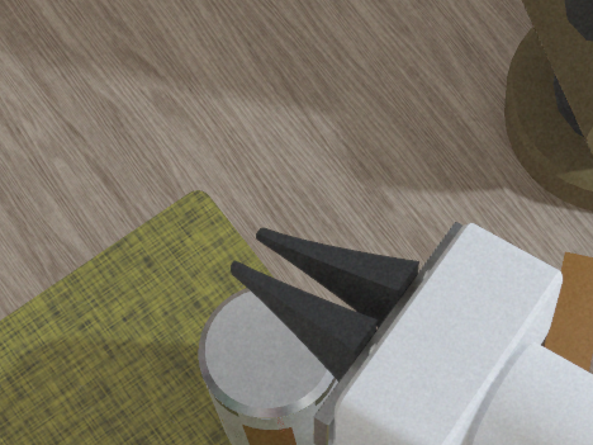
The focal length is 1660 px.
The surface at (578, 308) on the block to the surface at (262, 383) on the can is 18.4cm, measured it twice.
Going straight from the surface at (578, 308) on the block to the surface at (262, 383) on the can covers 18.4cm.
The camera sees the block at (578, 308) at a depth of 87.5cm.
